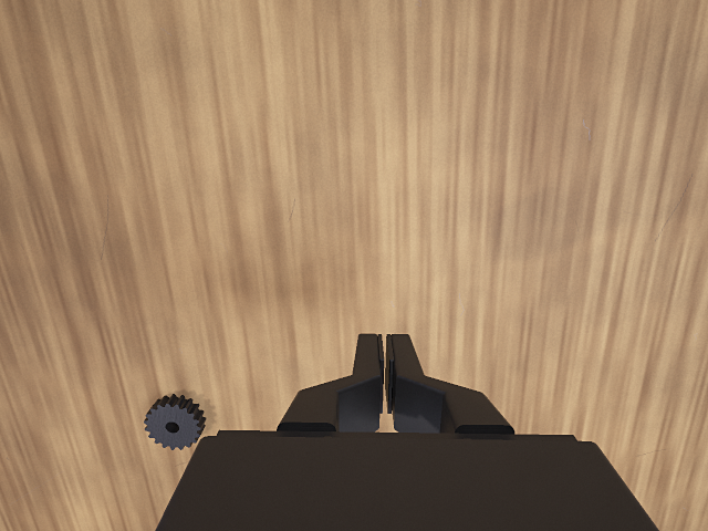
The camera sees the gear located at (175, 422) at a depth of 23.8cm.
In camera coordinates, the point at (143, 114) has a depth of 19.3cm.
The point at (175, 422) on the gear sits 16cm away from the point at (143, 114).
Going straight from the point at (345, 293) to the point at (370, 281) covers 1.4cm.
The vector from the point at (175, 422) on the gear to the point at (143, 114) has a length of 16cm.
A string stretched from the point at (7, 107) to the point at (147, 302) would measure 10.6cm.
